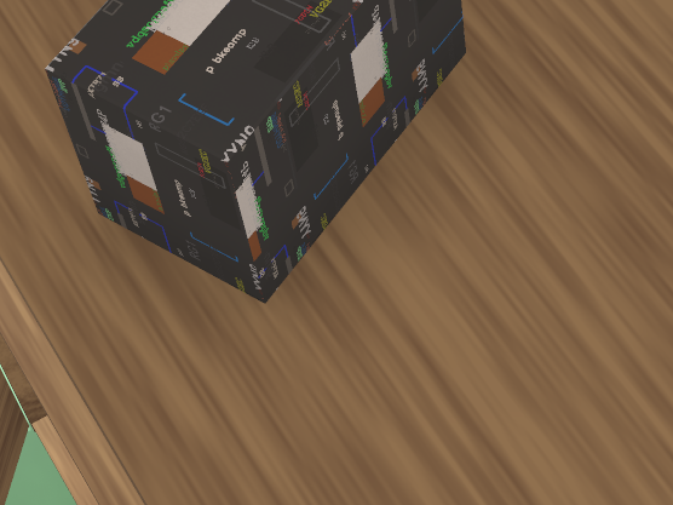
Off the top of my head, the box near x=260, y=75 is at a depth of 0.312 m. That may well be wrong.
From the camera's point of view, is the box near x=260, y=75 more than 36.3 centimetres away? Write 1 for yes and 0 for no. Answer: 1
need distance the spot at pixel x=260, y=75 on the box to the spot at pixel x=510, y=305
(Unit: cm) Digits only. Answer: 10.7
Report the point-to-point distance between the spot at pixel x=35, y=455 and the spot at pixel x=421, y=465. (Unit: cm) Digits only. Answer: 74.5
